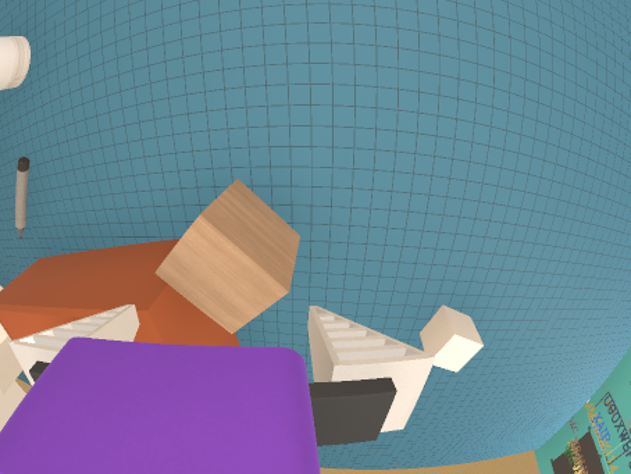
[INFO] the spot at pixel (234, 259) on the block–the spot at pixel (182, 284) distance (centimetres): 3.1
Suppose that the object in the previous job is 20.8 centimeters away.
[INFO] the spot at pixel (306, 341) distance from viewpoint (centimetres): 21
